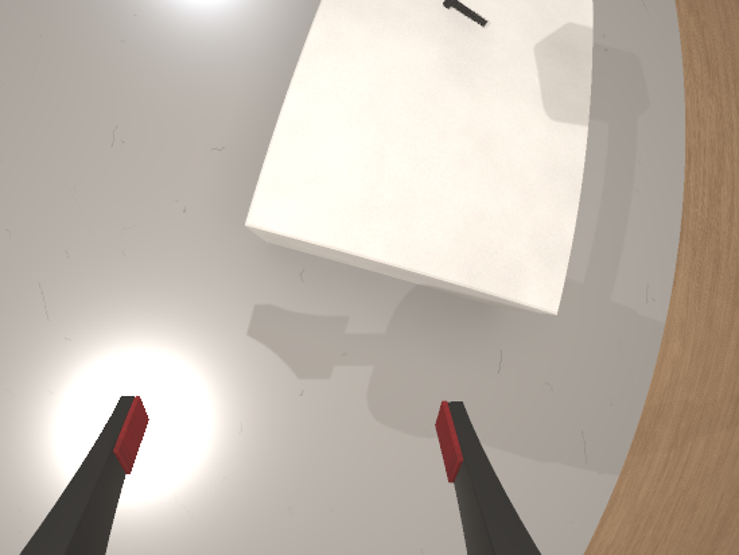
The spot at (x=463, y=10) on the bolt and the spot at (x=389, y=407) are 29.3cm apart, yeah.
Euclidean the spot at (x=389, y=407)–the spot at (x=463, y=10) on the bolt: 29.3cm.
